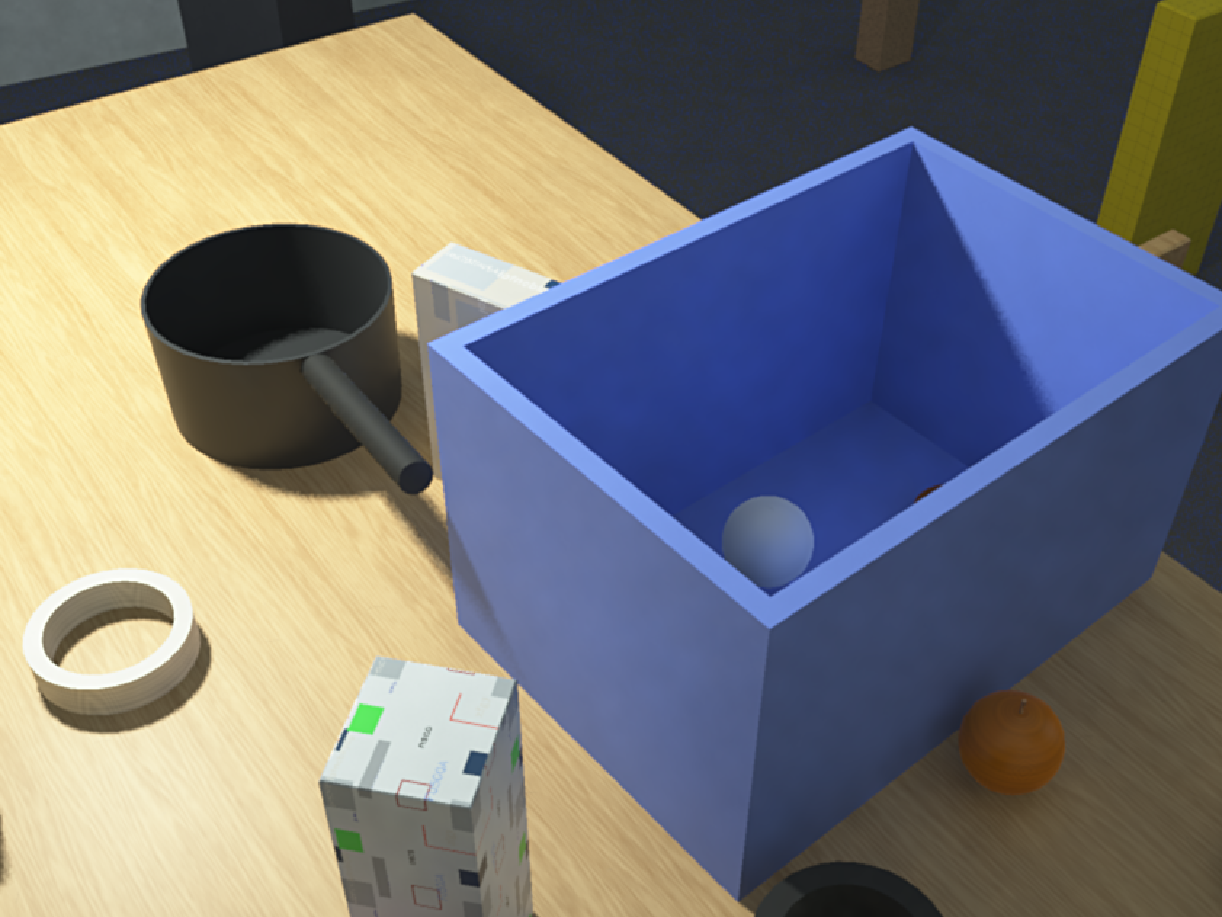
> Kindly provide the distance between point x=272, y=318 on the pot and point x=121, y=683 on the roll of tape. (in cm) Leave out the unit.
37.1
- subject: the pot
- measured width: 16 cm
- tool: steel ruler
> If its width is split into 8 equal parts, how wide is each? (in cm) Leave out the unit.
2
